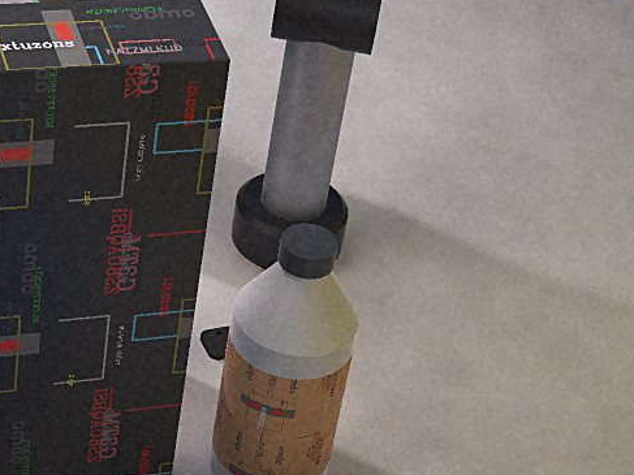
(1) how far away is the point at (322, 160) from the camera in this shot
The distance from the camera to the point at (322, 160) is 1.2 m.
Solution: 1.2 m.
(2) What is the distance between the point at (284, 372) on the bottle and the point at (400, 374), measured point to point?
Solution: Around 0.183 m.
